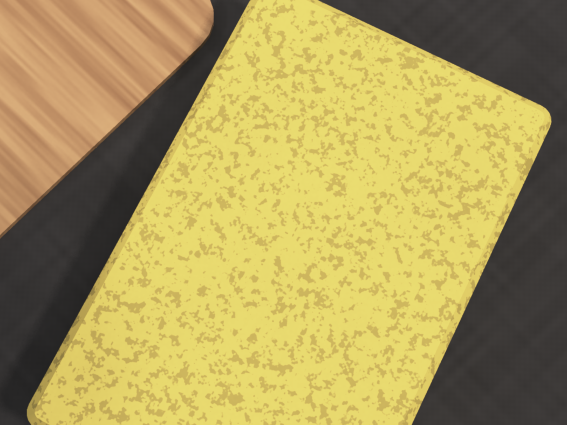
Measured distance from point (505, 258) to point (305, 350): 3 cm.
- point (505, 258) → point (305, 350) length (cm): 3
